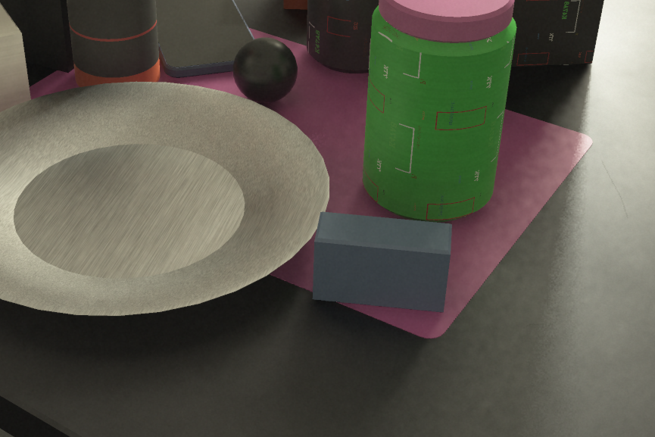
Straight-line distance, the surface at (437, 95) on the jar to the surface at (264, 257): 13 cm.
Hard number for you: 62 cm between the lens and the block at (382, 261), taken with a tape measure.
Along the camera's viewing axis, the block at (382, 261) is 62 cm out.
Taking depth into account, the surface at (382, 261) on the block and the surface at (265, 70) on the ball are 21 cm apart.
